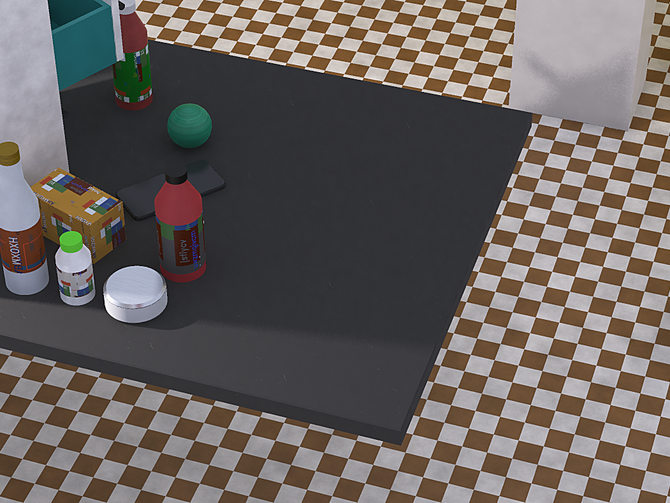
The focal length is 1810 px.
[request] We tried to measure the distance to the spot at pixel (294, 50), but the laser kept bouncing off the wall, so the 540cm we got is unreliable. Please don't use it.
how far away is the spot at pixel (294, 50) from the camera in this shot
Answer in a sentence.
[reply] The camera sees the spot at pixel (294, 50) at a depth of 421cm.
